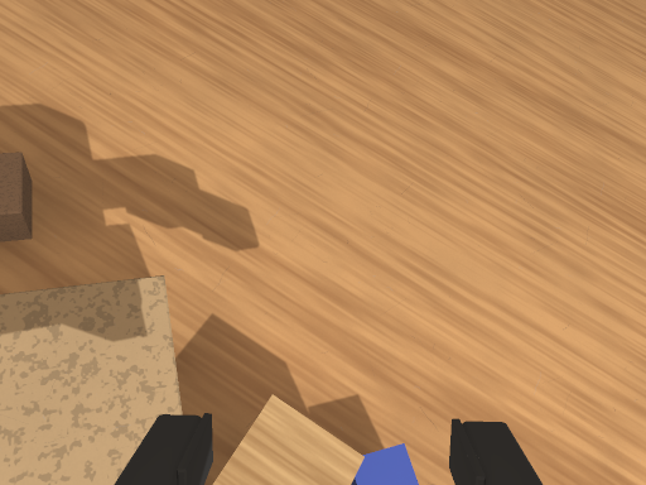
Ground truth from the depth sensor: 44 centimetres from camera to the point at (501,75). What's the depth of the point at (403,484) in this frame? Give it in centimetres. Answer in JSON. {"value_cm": 23}
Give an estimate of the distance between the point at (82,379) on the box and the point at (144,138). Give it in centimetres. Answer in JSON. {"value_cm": 17}
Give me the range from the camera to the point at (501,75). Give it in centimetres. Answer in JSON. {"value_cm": 44}
